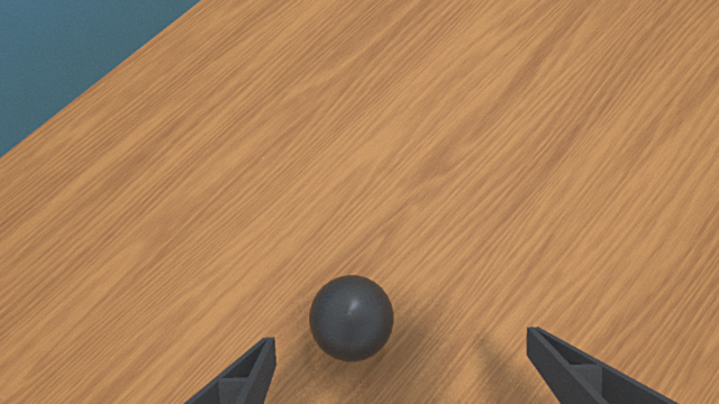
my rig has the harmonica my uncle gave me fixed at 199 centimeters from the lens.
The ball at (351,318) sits 20 centimeters from the camera.
